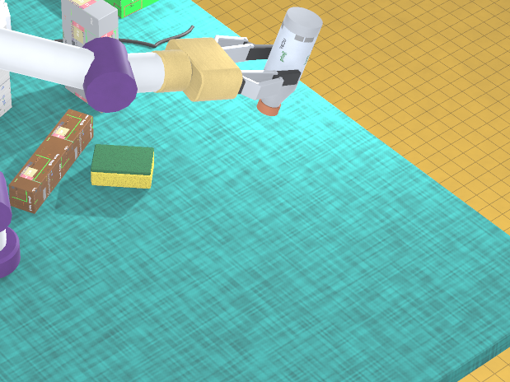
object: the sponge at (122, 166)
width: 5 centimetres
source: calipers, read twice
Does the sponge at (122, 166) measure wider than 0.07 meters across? No
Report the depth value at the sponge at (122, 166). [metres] About 2.26 meters
